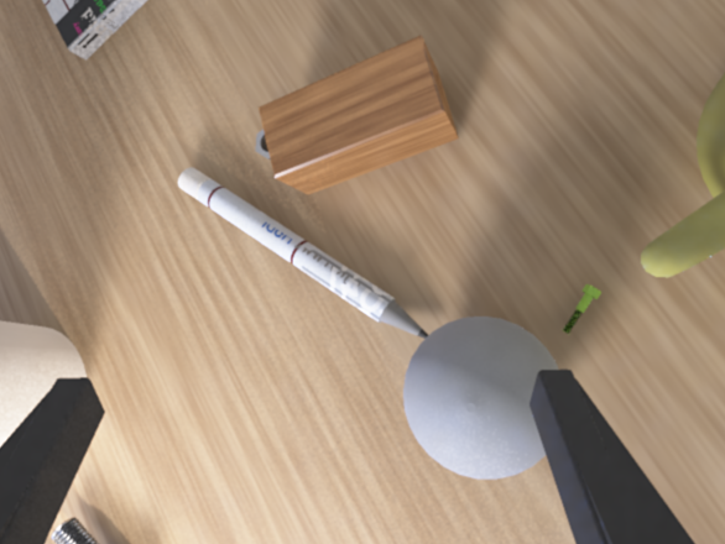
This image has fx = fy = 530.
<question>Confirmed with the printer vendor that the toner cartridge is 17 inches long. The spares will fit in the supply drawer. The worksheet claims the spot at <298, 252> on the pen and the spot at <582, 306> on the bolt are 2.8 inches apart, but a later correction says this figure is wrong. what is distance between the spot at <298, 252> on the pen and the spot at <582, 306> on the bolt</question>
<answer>4.1 inches</answer>
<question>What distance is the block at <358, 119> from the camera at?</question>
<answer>7.1 inches</answer>
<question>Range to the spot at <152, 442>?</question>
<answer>9.2 inches</answer>
